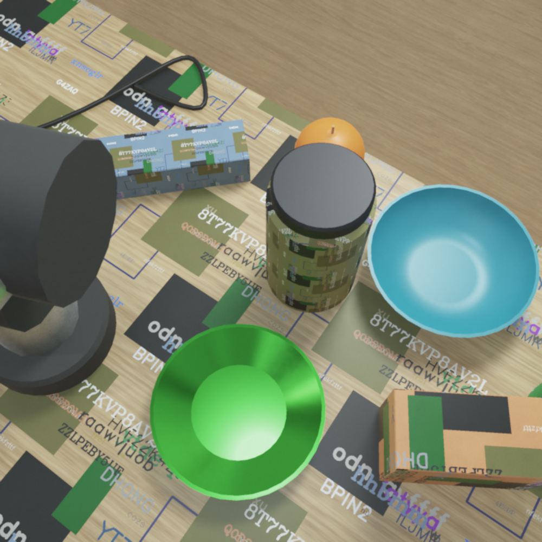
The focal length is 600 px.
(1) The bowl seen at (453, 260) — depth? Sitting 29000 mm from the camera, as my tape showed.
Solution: I think there's been a mix-up: it looks like 572 mm, not 29000 mm.
